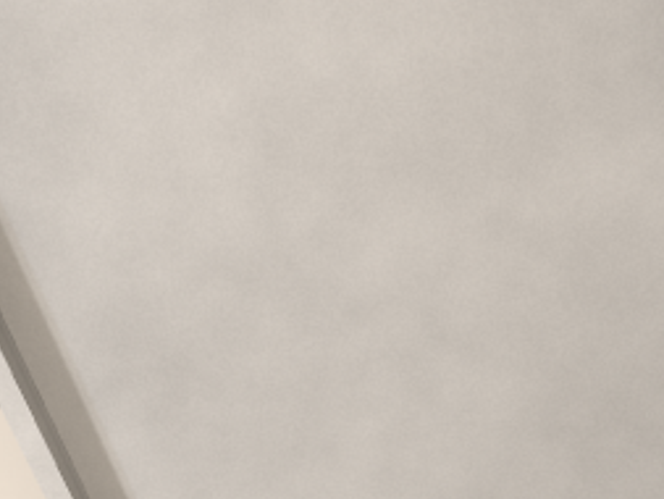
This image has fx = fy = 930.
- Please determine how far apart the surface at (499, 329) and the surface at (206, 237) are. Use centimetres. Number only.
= 7.1
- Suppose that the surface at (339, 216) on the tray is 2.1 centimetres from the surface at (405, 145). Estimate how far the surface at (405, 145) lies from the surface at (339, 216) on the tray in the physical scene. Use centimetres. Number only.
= 2.1
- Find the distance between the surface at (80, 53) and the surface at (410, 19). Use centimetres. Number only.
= 6.9
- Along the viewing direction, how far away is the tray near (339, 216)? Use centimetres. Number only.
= 20.9
